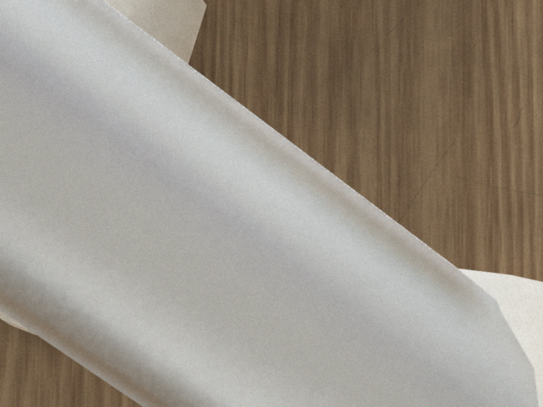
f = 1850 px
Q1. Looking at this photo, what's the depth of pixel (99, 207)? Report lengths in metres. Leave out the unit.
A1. 0.378

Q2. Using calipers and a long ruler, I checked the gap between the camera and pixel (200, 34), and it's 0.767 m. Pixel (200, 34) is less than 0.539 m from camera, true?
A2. No.

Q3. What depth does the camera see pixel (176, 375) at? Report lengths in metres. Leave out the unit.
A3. 0.398

